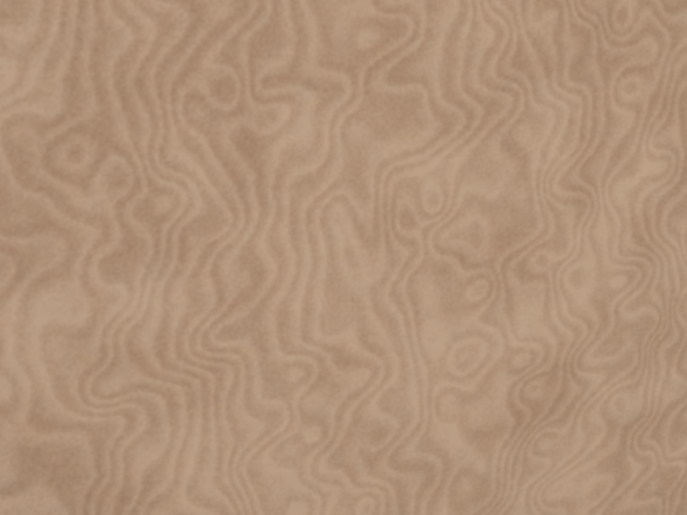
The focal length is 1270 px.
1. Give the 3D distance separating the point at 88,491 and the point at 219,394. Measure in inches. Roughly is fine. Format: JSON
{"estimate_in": 1}
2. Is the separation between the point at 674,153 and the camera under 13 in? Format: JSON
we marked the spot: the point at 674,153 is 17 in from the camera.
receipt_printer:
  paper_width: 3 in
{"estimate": false}
